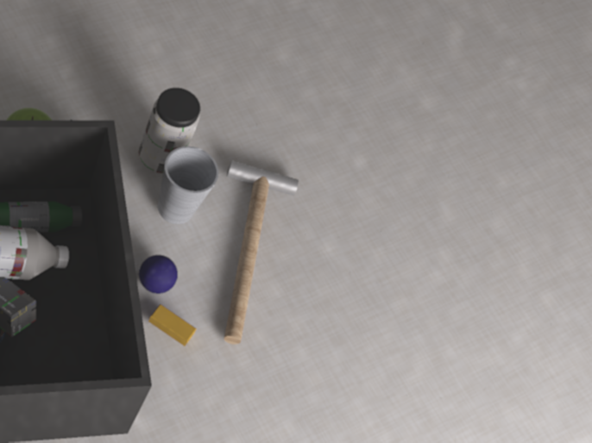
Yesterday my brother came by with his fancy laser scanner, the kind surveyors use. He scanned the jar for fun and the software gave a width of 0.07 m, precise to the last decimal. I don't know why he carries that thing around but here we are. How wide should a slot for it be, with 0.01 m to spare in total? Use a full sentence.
Going by the figure you gave, it's 0.08 m.
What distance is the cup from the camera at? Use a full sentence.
Relative to the camera, the cup sits at a depth of 1.95 m.
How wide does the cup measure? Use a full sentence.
The width across the cup works out to 0.12 m.
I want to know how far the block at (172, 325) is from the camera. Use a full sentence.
The range from the camera to the block at (172, 325) is 1.84 m.
